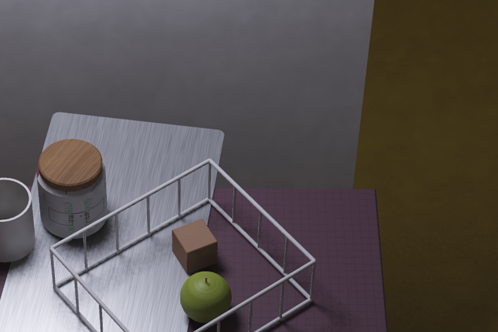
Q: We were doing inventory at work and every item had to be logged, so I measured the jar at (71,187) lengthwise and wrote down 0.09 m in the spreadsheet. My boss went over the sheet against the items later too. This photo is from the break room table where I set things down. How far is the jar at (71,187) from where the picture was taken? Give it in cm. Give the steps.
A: Physical span ≈ 9.0 cm (from the question)
Opposite edges: (69, 139), (74, 233)
Span in the image = sqrt((74 - 69)^2 + (233 - 139)^2) = 94 px
Focal length ≈ 1720 px
Depth = focal length * physical span / span in the image = 1720 * 9.0 / 94 = 164.7 cm
